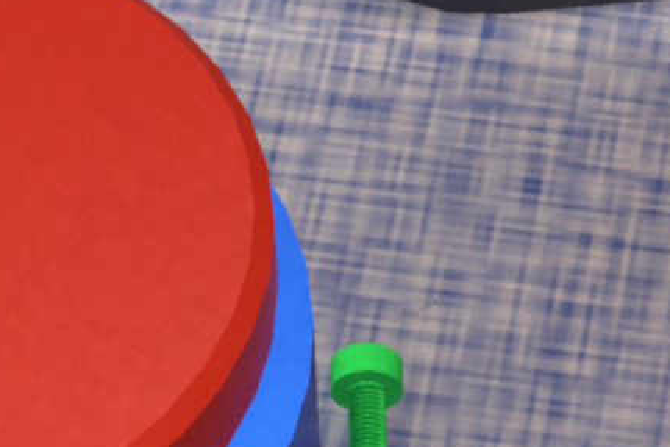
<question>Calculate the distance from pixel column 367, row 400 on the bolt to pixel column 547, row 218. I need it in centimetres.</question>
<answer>Straight line: 4 centimeters.</answer>
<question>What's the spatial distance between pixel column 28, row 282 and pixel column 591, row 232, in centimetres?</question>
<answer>~16 centimeters</answer>
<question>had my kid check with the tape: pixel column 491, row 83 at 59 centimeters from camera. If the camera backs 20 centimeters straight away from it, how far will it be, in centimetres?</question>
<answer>That comes to 79 centimeters.</answer>
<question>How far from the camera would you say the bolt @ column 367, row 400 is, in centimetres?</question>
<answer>The camera is 55 centimeters from the bolt @ column 367, row 400.</answer>
